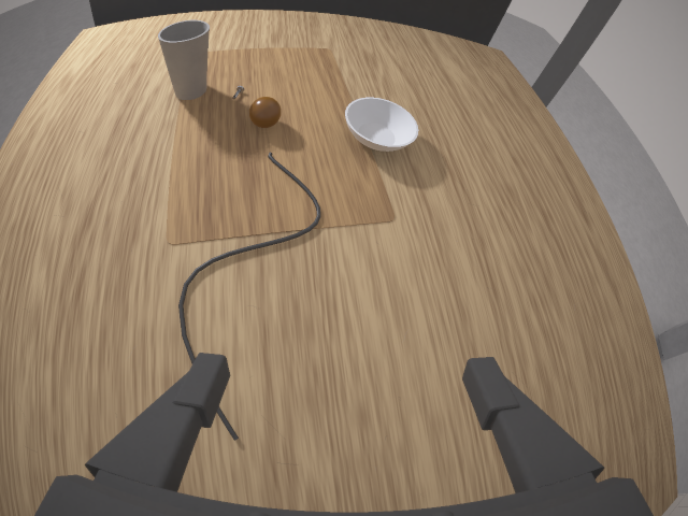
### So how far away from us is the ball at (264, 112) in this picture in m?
Looks like 0.389 m.

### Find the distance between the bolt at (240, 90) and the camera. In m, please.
Looks like 0.441 m.

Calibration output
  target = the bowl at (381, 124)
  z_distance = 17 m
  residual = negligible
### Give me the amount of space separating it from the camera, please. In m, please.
I think there's been a mix-up: it looks like 0.464 m, not 17 m.

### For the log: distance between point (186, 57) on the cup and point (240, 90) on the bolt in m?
I'd say 0.103 m.

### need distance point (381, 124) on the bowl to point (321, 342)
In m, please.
Looks like 0.323 m.

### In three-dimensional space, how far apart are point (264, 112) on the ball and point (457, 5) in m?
About 0.719 m, straight-line.

